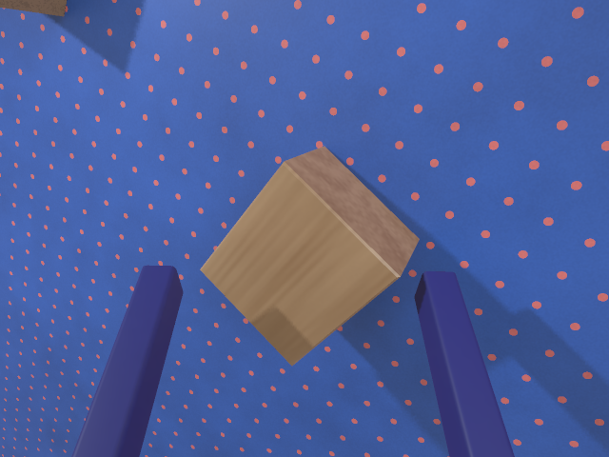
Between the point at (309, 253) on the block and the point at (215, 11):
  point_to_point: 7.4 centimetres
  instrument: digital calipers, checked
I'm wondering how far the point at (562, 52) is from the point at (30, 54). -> ~16.8 centimetres
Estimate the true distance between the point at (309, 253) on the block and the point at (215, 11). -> 7.4 centimetres
